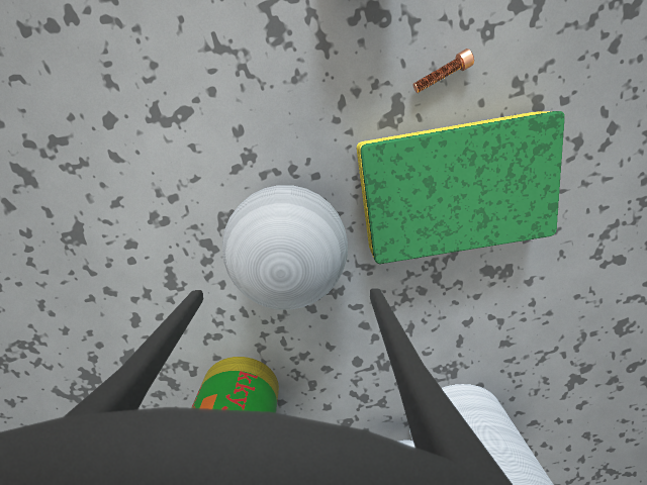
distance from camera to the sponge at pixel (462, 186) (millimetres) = 186
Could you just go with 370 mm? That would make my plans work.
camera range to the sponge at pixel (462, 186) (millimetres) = 186
